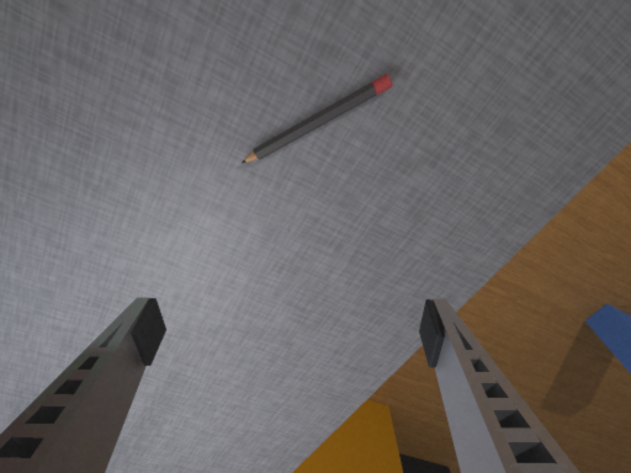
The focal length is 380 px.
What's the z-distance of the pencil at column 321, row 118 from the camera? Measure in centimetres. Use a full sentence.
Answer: The depth of the pencil at column 321, row 118 is 28.9 centimetres.
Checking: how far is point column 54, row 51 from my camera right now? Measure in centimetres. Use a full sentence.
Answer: The z-distance from the camera to point column 54, row 51 is 26.6 centimetres.
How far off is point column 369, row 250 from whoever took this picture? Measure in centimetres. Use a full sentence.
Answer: Measured from the camera, point column 369, row 250 is 37.2 centimetres away.
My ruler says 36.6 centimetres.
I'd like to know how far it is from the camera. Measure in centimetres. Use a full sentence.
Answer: The distance from the camera to point column 369, row 250 is 36.6 centimetres.
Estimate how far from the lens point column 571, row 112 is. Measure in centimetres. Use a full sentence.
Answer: The range from the camera to point column 571, row 112 is 29.9 centimetres.
